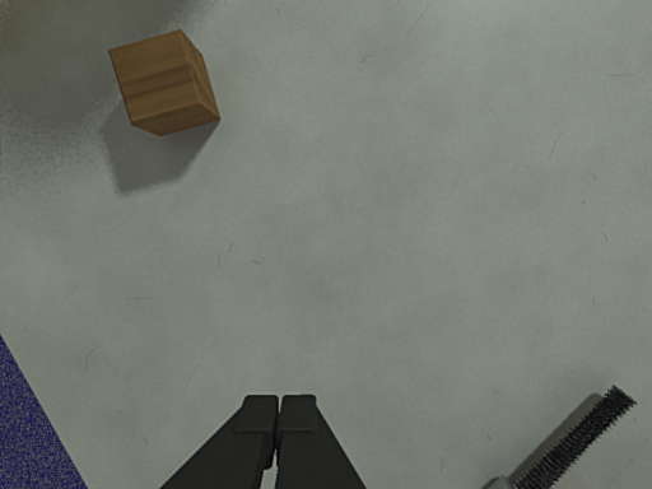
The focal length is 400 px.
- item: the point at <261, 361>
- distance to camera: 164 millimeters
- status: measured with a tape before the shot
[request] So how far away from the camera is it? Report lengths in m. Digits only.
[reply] 0.164
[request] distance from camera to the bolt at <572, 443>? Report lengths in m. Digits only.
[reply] 0.156
